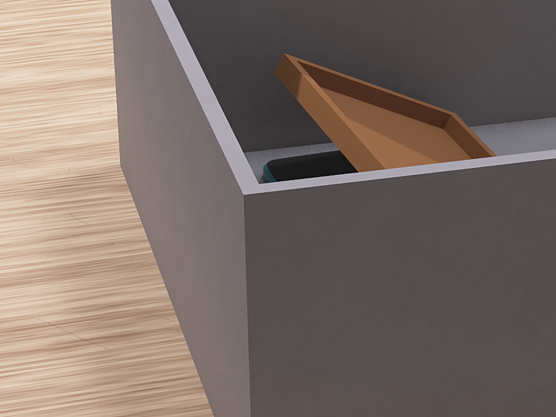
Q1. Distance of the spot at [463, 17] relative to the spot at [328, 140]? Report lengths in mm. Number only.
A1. 113

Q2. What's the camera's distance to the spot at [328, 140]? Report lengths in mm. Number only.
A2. 1411

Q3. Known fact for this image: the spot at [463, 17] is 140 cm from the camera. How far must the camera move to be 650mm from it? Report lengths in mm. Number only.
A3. 750

